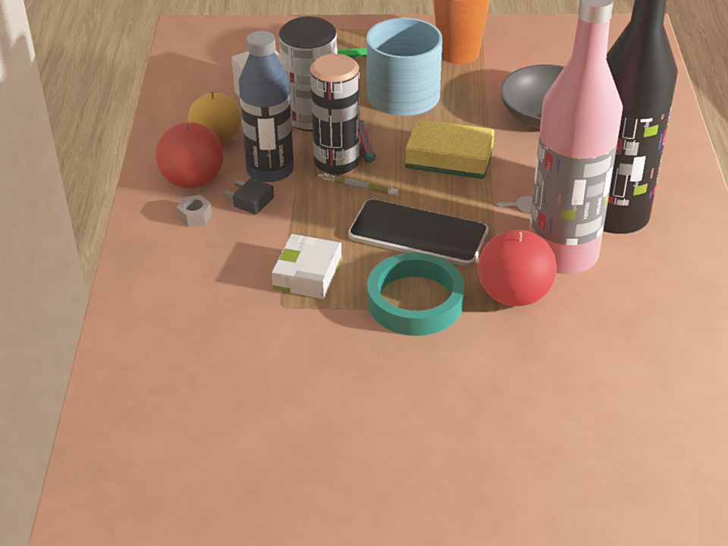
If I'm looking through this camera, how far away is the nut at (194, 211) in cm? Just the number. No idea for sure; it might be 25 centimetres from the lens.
134.7
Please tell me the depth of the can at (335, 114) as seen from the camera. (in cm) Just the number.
135.7
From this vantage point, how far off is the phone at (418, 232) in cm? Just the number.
133.1
